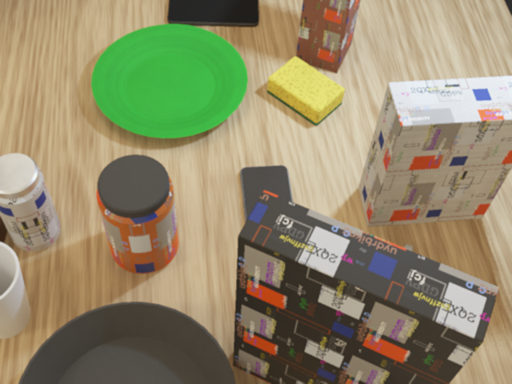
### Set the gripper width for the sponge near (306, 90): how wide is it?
approximately 0.07 m

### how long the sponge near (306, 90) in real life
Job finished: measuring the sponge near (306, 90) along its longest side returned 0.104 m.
0.104 m

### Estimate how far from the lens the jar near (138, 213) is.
approximately 0.759 m

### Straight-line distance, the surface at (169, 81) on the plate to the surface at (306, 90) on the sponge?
approximately 0.212 m

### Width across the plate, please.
approximately 0.234 m

